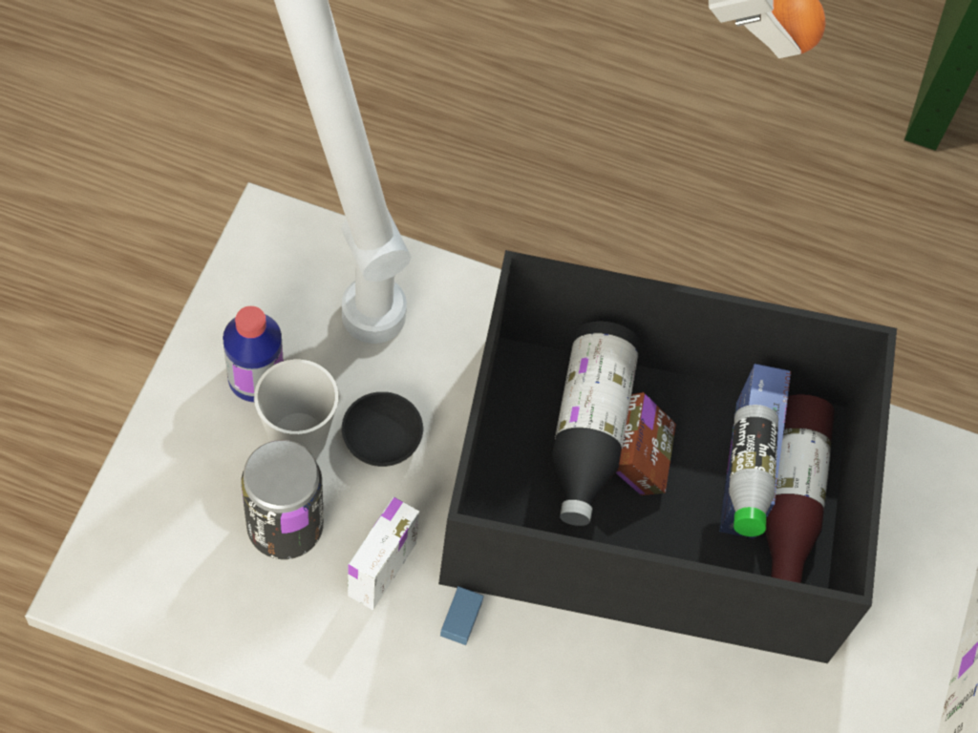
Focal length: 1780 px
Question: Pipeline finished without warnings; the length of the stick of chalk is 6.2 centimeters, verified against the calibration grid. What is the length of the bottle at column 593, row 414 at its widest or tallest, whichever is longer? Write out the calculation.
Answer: Distance ~ 178.3 cm
Opposite edges: (573, 524), (610, 323)
Size in the image = sqrt((610 - 573)**2 + (524 - 323)**2) = 204 px
True size = distance * size in the image / focal length = 178.3 * 204 / 1780 = 20.4 cm
